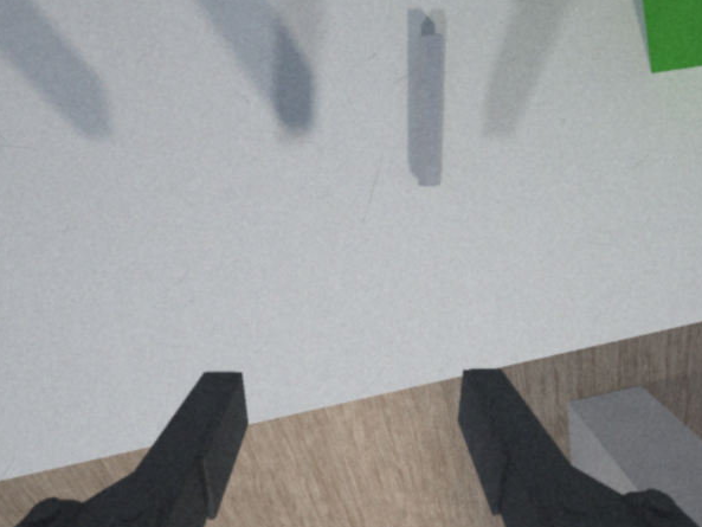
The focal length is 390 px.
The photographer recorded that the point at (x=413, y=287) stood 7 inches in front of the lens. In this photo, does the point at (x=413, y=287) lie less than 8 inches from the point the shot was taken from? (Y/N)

Y

